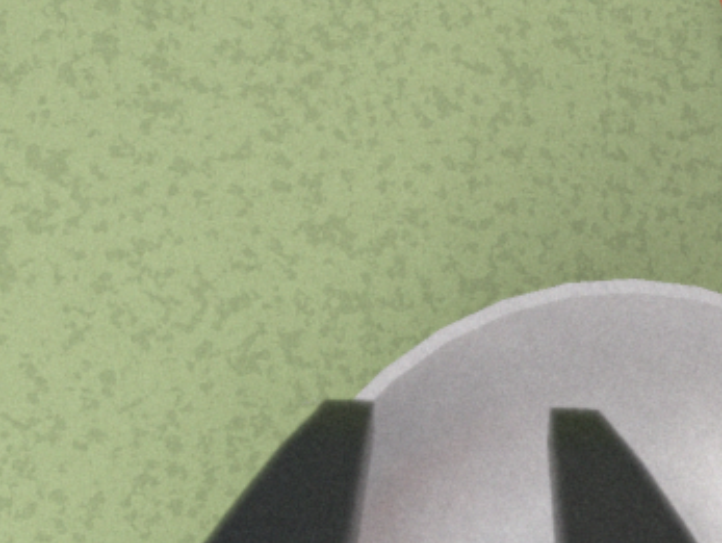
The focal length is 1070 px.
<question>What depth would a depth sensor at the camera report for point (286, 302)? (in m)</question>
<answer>Point (286, 302) sits 0.283 m from the camera.</answer>
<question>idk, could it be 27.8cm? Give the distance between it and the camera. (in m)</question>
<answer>The distance between the lens and point (286, 302) is 0.283 m.</answer>
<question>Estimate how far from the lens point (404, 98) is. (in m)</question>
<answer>The distance between the lens and point (404, 98) is 0.3 m.</answer>
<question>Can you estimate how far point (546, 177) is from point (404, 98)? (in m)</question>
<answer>In the real scene, point (404, 98) and point (546, 177) are separated by 0.046 m, point to point.</answer>
